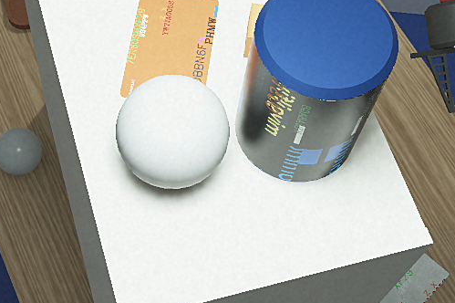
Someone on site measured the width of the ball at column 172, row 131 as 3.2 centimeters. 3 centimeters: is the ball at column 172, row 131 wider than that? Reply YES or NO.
YES
